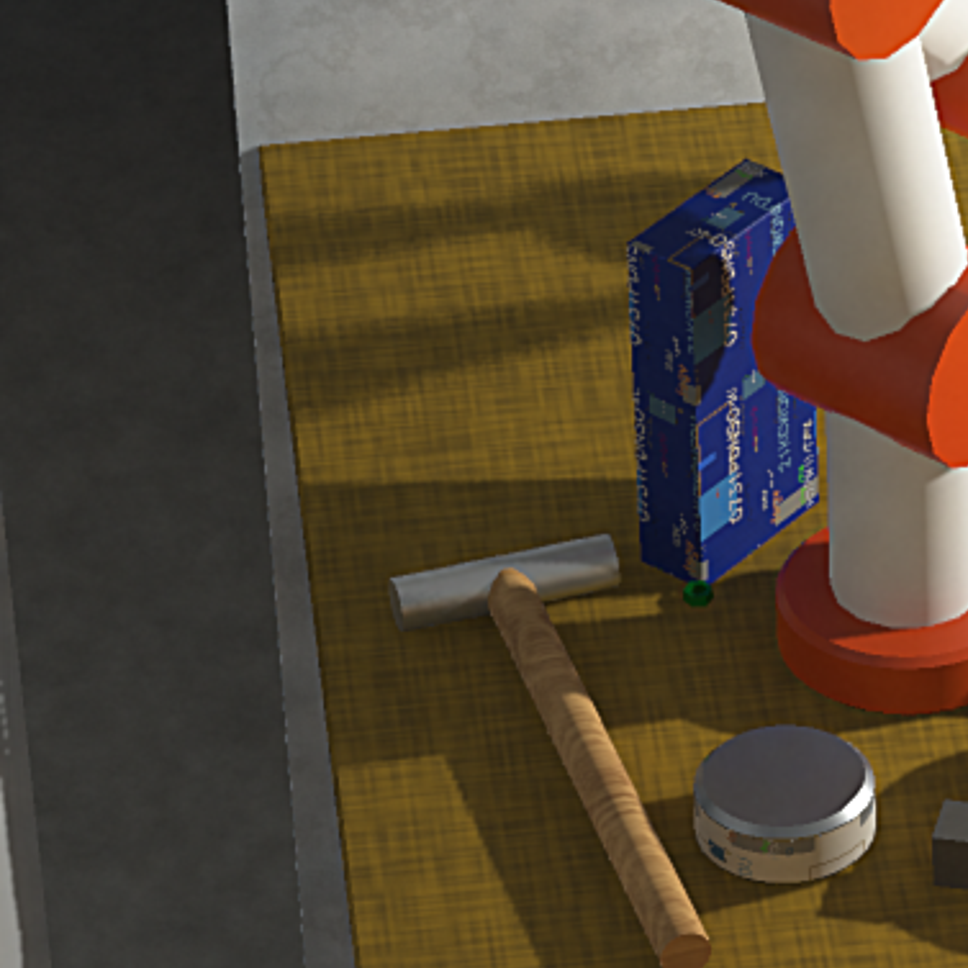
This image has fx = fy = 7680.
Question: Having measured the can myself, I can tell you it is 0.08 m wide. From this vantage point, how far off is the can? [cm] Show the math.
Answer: Actual size ≈ 8.0 cm (your figure)
Endpoints: (694, 806), (874, 806)
Apparent size = 874 − 694 = 180 px
Depth = focal length × actual size / apparent size = 7680 × 8.0 / 180 = 341.3 cm
